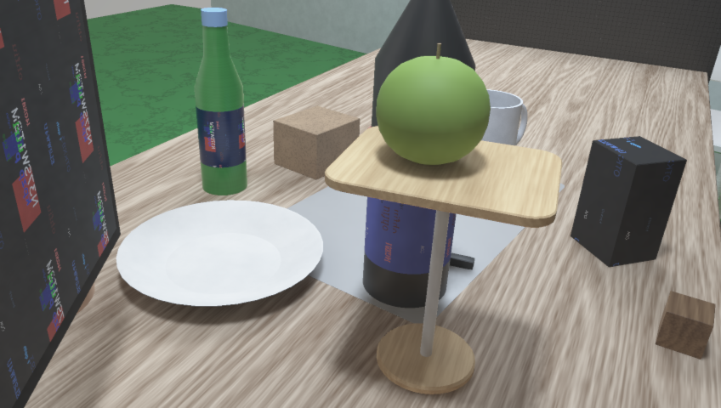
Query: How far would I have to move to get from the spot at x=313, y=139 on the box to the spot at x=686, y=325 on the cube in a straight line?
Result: Approximately 49.7 centimeters
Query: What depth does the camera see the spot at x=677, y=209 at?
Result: Approximately 81.9 centimeters
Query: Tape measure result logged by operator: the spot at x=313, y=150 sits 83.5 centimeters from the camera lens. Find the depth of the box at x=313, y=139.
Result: Approximately 82.8 centimeters
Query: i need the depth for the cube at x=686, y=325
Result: Approximately 54.1 centimeters
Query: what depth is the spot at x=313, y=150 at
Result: 83.5 centimeters
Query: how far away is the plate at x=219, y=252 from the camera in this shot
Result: Approximately 66.3 centimeters
